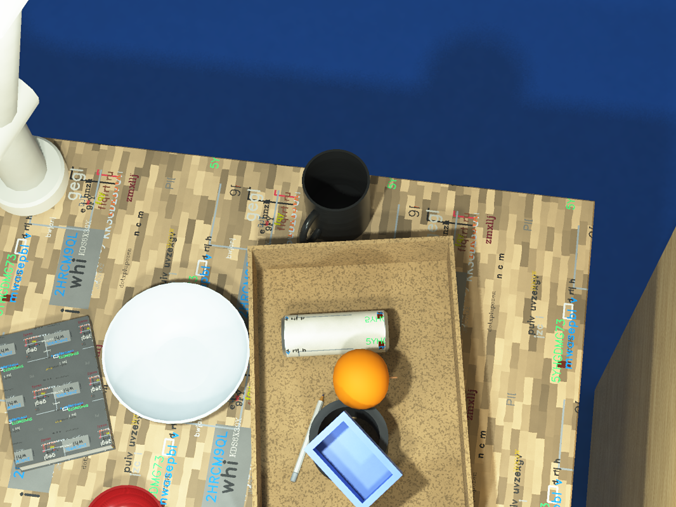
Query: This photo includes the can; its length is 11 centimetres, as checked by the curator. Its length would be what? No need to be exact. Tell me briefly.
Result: From what you told me, 11 centimetres.
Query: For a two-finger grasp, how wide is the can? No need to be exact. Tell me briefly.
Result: 4 centimetres wide.
